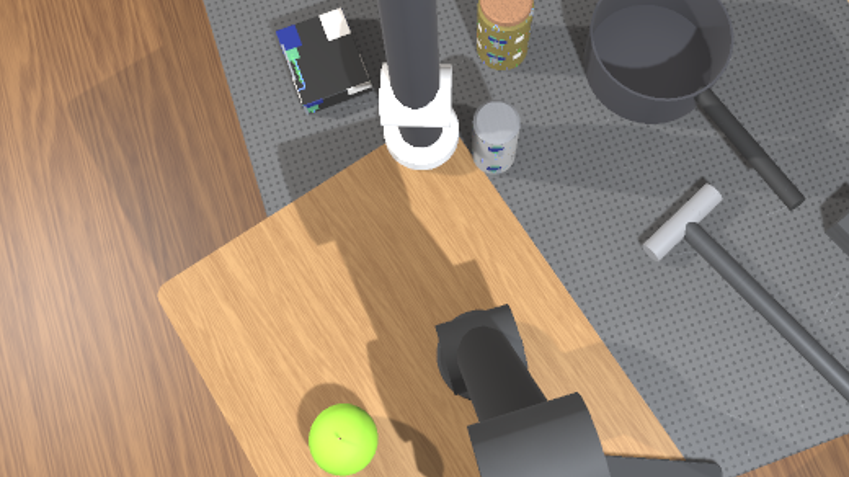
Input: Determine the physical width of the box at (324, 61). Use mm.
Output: around 87 mm
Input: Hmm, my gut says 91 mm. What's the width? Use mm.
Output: around 87 mm
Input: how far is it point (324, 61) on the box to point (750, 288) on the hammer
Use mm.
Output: around 578 mm
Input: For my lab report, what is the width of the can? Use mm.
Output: around 49 mm
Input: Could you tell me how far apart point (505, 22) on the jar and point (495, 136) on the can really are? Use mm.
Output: around 133 mm
